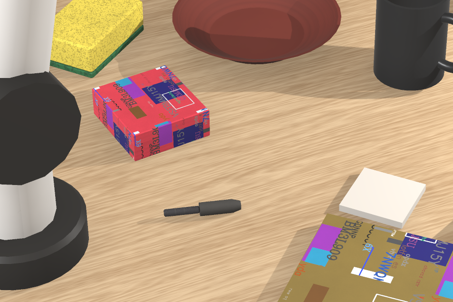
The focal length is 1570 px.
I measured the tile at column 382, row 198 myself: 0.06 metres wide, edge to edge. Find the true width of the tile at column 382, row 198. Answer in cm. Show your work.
Real size = 6.0 cm (your figure)
No estimate is needed, so the answer is 6.0 cm.
